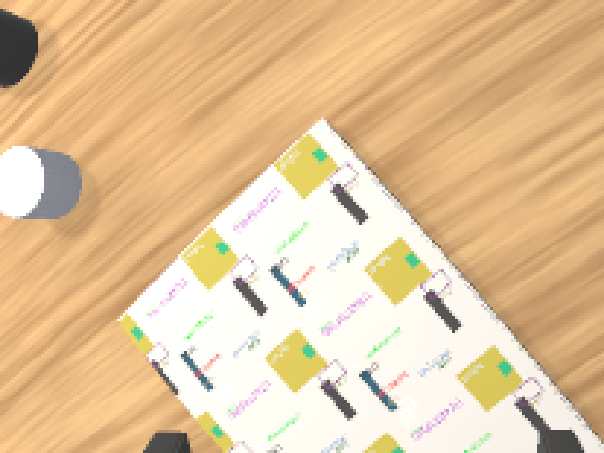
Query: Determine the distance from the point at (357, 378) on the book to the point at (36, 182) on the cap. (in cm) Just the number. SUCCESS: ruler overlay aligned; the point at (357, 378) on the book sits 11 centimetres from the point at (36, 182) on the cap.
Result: 11
